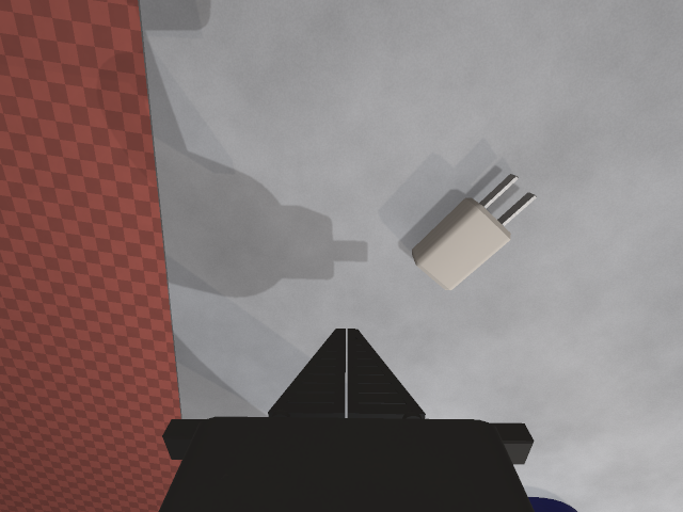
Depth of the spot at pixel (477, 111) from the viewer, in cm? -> 13.9
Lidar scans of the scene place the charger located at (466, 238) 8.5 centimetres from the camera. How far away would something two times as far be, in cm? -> 17
